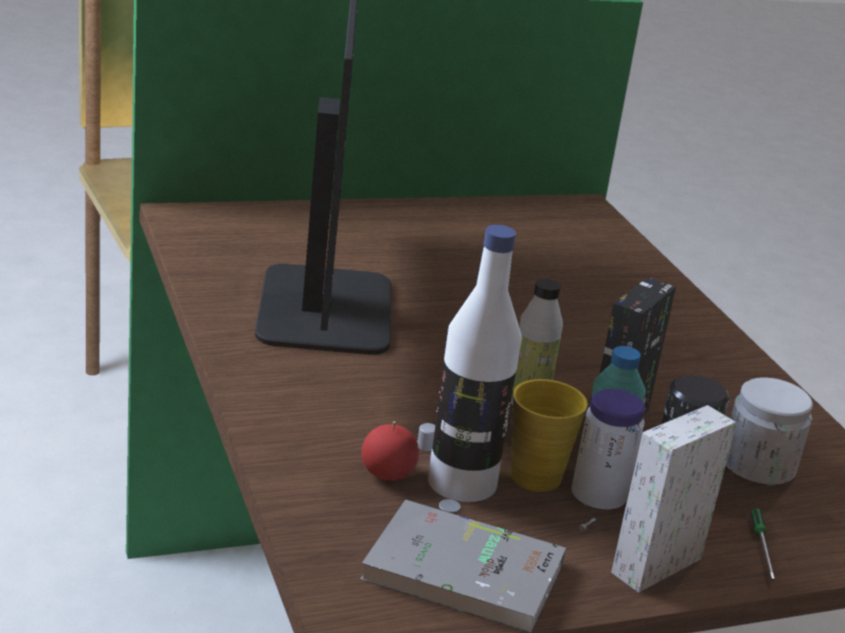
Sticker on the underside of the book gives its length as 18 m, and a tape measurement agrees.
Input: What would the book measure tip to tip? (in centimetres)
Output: I think there's been a mix-up: it looks like 18 cm, not 18 m.
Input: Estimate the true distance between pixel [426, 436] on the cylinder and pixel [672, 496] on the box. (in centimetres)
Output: 32 cm
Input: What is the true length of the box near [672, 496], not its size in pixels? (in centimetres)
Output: 18 cm
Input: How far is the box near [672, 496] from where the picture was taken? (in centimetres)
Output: 135 cm
